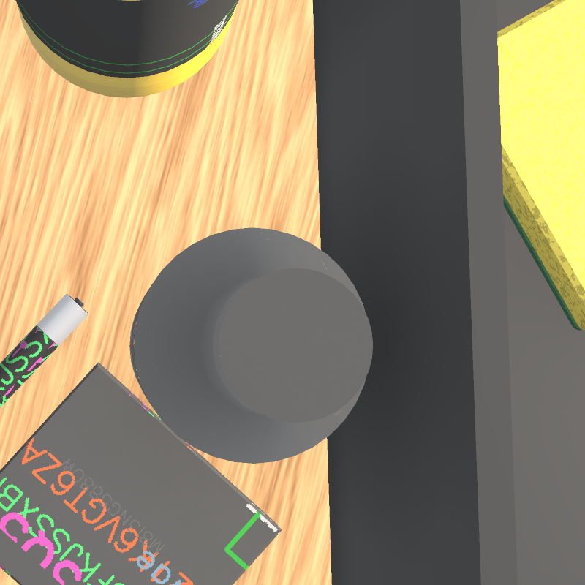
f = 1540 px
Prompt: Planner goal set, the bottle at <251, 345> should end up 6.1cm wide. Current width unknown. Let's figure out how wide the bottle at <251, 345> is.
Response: 5.9cm

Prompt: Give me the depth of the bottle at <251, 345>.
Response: 30cm

